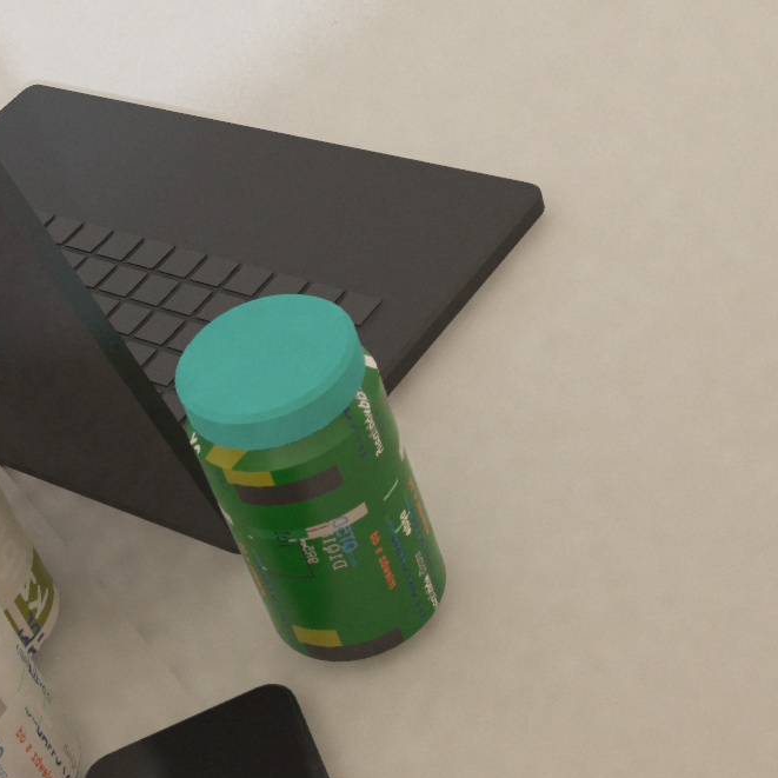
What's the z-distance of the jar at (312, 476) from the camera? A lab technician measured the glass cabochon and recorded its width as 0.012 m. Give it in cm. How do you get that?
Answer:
Actual span ≈ 6.1 cm
Opposite edges: (225, 518), (400, 438)
Apparent span = √((400 - 225)² + (518 - 438)²) = 192 px
Focal length ≈ 1810 px
Depth = focal length · actual span / apparent span = 1810 · 6.1 / 192 = 57.5 cm
